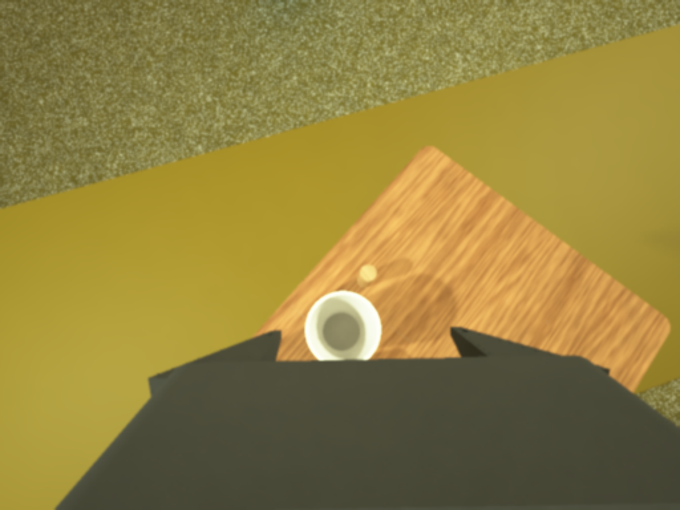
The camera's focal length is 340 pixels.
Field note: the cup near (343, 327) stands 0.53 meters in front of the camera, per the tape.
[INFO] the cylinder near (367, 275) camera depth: 0.49 meters
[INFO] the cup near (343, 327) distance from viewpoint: 0.53 meters
